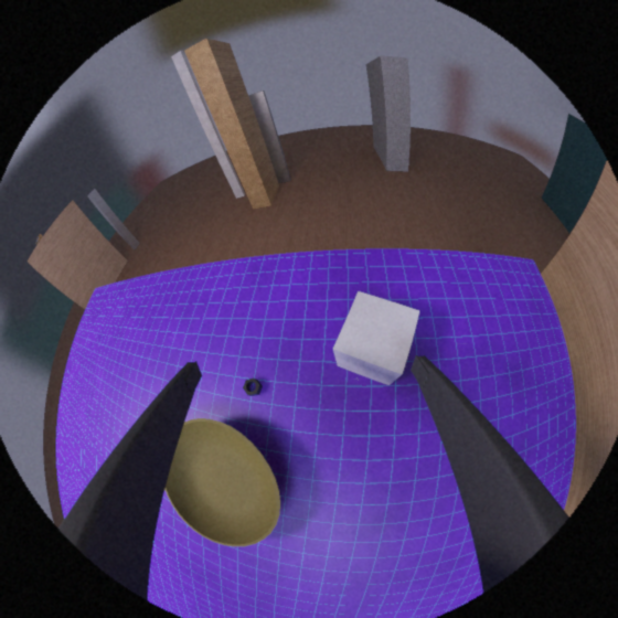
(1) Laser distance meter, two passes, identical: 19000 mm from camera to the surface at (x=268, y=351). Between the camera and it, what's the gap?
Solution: About 207 mm, going by the photo. Is 19000 mm a typo?
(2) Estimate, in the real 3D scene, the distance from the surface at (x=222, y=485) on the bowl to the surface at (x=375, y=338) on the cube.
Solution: Approx. 201 mm.
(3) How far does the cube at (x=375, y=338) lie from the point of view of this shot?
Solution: Approx. 140 mm.
